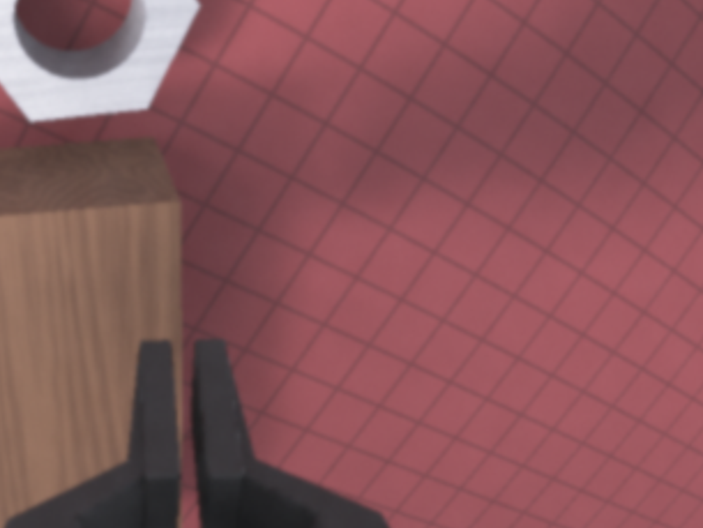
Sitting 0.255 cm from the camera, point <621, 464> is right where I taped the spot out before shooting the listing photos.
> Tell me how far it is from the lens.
0.255 cm can't be right. It looks like about 0.255 m.
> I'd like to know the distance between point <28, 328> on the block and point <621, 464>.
0.169 m
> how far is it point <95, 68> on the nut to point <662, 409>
0.173 m
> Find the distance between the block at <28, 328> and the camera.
0.149 m
